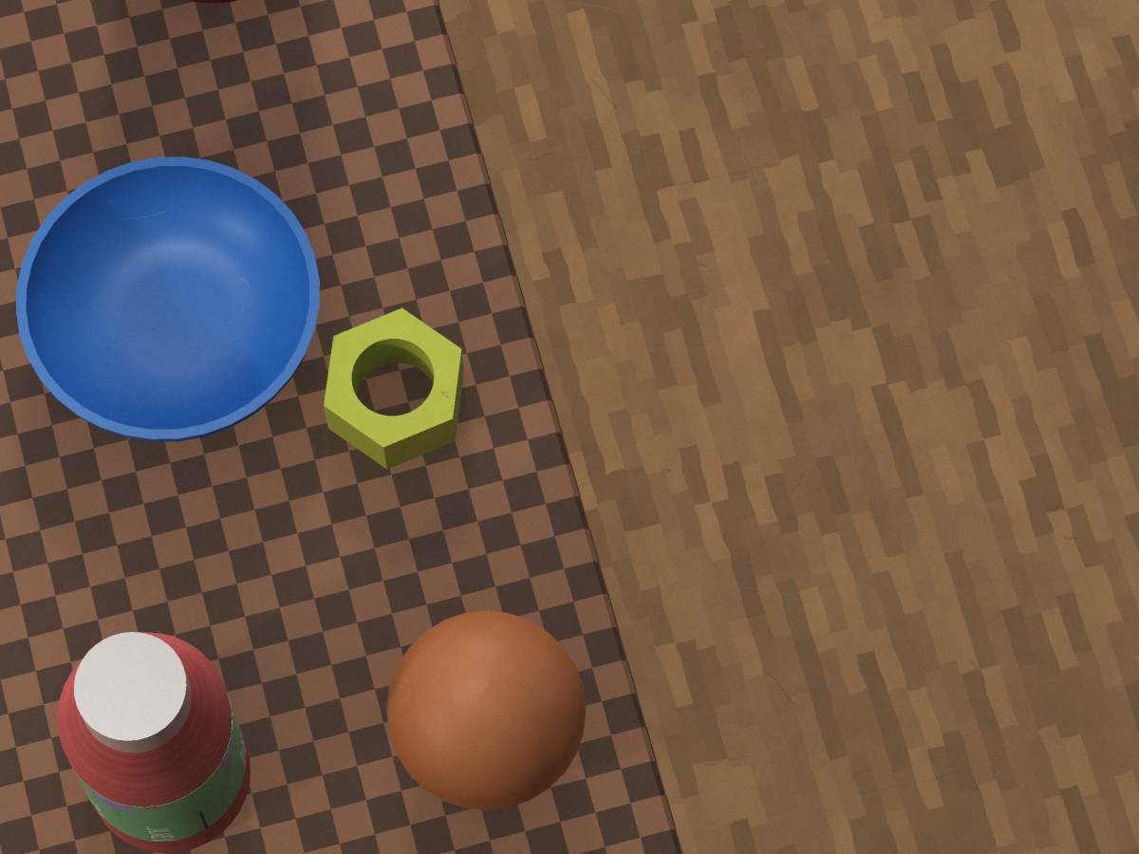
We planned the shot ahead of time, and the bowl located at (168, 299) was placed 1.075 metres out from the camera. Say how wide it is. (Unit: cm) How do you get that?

Distance = 107.5 cm, as given
Opposite edges: (16, 299), (319, 299)
Apparent span = 319 - 16 = 303 px
Focal length ~ 3610 px
Real span = distance * apparent span / focal length = 107.5 * 303 / 3610 = 9.0 cm
